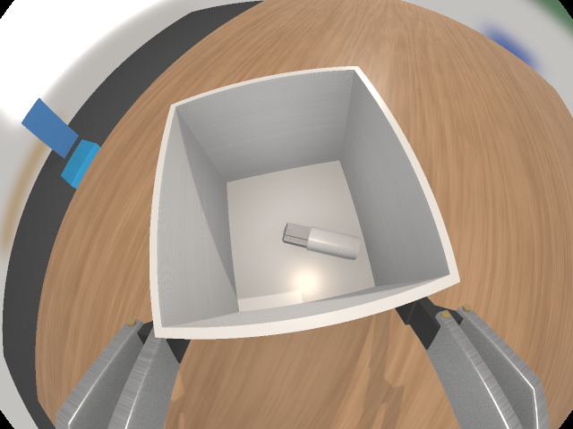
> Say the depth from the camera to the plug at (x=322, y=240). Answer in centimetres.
12.1 centimeters
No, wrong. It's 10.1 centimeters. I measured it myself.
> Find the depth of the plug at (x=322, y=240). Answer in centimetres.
10.1 centimeters
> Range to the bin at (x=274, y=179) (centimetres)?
12.9 centimeters
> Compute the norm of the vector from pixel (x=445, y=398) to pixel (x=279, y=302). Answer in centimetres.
12.5 centimeters
